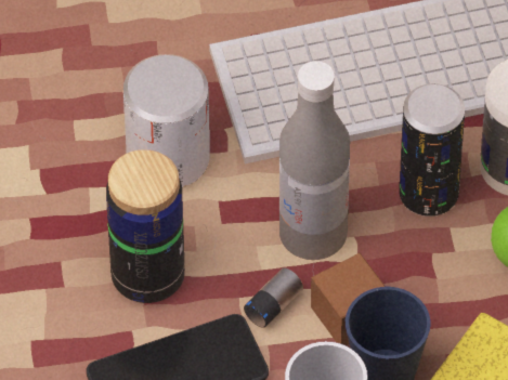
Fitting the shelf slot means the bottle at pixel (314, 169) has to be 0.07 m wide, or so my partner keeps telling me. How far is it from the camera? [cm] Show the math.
Real size ≈ 5.9 cm
Edges: (279, 160), (349, 160)
Size in the image = 349 − 279 = 70 px
Focal length ≈ 3660 px
Distance from the camera = focal length × real size / size in the image = 3660 × 5.9 / 70 = 308.5 cm
